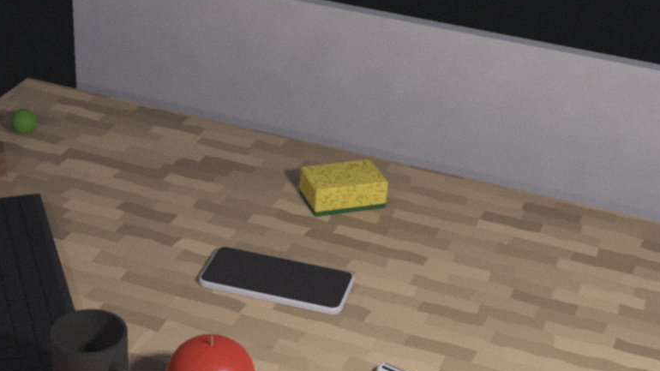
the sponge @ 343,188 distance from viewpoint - 1.42 metres
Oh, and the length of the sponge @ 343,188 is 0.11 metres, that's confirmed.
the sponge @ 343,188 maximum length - 0.11 metres
